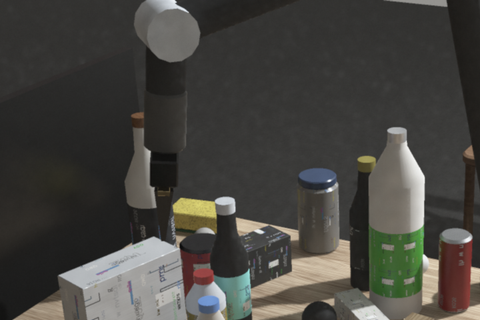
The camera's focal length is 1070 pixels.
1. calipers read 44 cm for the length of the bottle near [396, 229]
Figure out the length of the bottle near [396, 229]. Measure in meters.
0.44 meters
